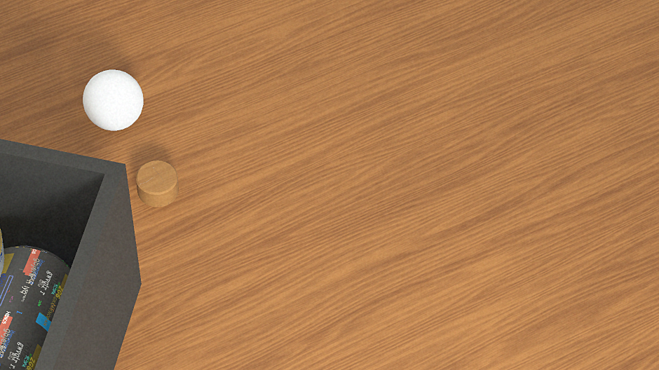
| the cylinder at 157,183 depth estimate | 944 mm |
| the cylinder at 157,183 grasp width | 34 mm |
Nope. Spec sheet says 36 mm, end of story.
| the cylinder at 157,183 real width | 36 mm |
